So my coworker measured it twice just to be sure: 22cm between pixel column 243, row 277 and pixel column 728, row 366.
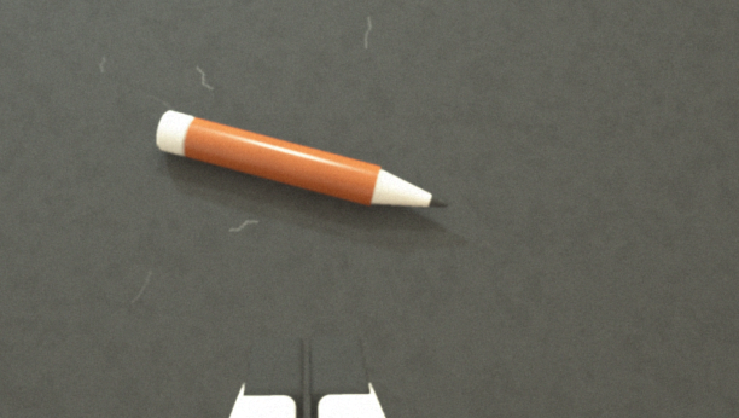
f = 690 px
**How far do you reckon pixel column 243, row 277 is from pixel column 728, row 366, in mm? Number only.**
220

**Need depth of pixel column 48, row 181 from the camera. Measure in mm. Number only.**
320

